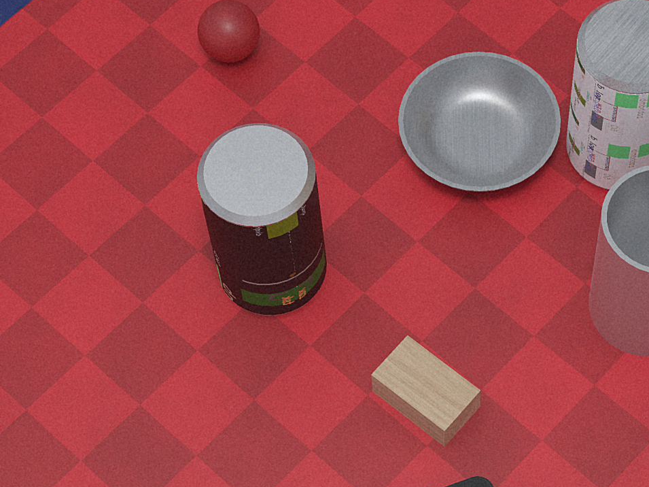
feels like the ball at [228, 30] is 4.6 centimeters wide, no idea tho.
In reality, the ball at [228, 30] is 3.9 centimeters wide.
